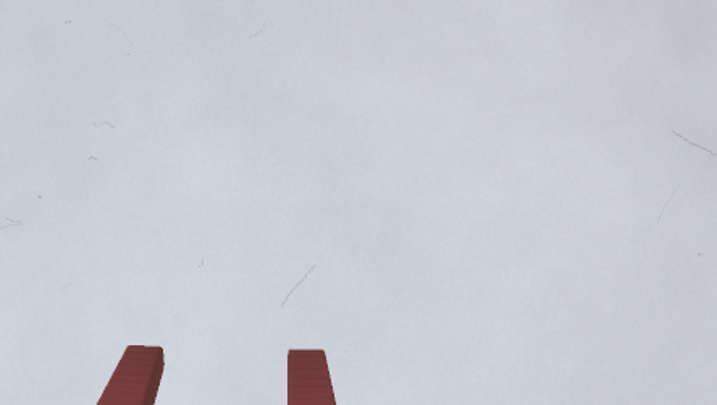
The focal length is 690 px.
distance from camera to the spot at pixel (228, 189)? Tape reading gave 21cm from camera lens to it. 21cm
